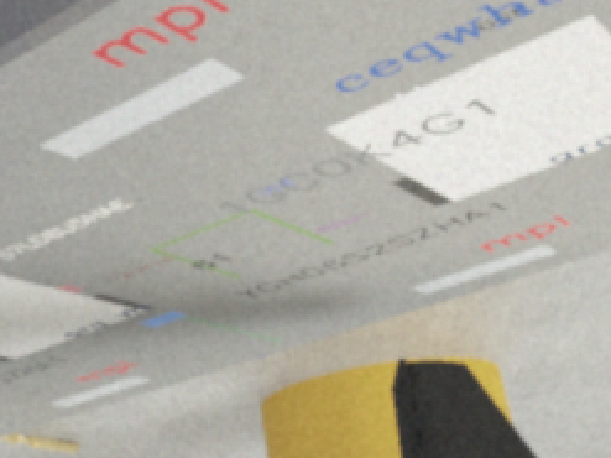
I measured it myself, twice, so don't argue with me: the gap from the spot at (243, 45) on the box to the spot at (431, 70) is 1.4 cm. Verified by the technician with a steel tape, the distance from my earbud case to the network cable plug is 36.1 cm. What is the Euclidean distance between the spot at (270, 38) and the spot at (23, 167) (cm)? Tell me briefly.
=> It comes to 2.2 cm.
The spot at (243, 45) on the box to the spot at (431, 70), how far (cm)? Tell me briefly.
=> I get 1.4 cm.
